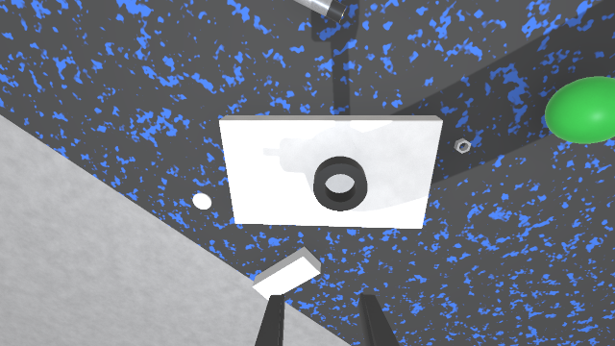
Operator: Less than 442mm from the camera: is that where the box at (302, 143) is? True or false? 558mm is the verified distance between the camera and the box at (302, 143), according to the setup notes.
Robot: false
